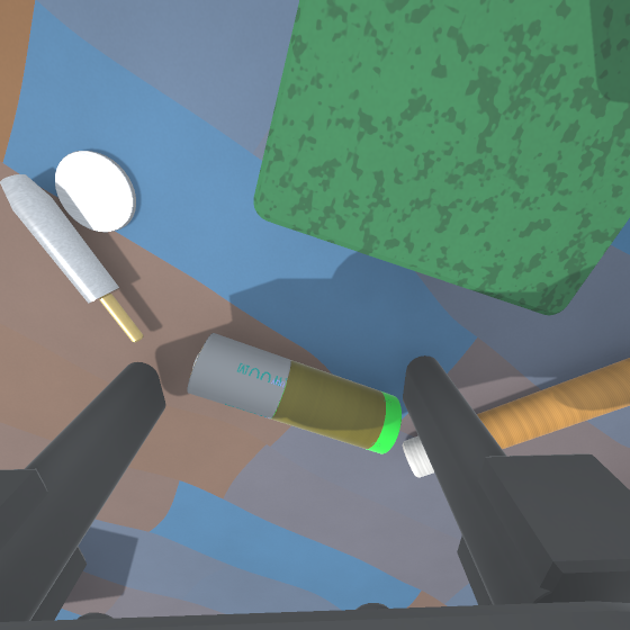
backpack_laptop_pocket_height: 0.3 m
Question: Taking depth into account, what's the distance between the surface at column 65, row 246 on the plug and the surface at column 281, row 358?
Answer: 0.072 m

